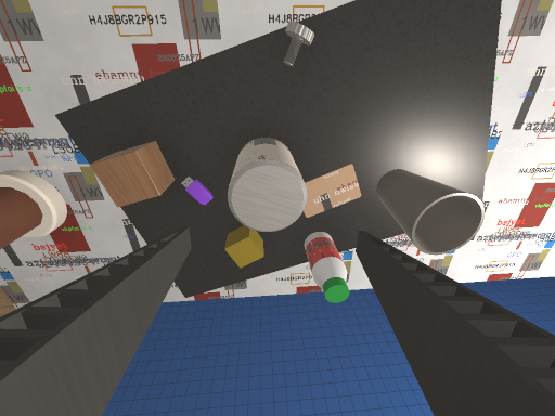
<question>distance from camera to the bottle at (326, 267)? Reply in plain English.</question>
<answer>Roughly 302 mm from the viewpoint.</answer>
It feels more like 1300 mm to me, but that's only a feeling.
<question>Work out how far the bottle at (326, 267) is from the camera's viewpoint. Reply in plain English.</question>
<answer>302 mm.</answer>
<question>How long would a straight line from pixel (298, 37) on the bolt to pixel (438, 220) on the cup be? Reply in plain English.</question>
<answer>About 261 mm apart.</answer>
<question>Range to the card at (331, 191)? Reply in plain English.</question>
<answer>Around 339 mm.</answer>
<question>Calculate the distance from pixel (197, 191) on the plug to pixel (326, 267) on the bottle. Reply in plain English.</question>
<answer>Approximately 195 mm.</answer>
